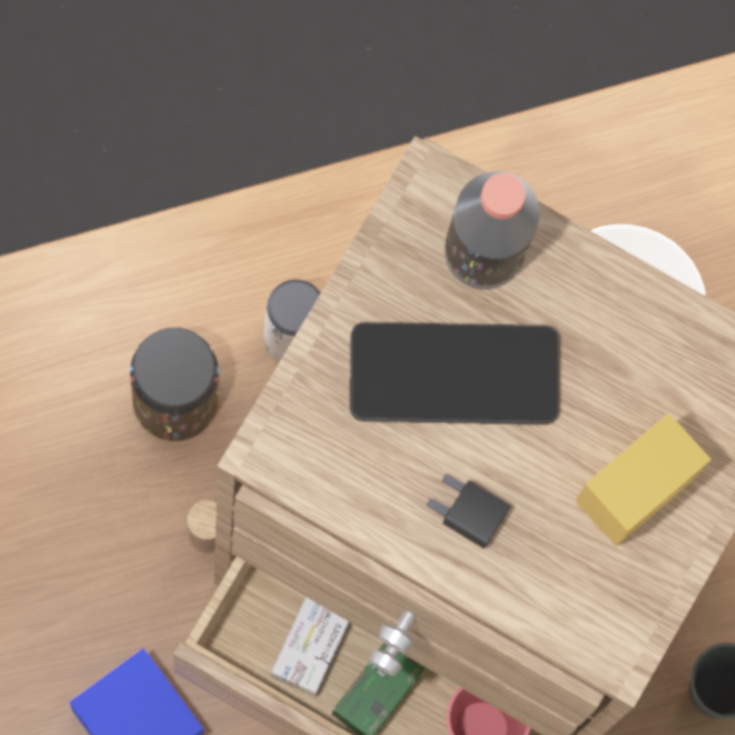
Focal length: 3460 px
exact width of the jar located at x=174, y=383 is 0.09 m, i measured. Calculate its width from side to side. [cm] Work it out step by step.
True span = 9.0 cm (from the question)
So the width is 9.0 cm.
